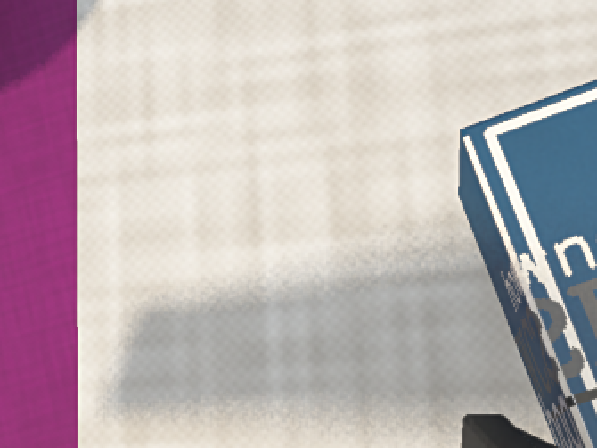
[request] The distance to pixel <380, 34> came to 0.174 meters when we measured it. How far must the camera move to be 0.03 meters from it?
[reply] 0.144 meters.
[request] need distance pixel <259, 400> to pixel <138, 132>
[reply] Around 0.052 meters.
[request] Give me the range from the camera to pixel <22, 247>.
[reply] Around 0.174 meters.
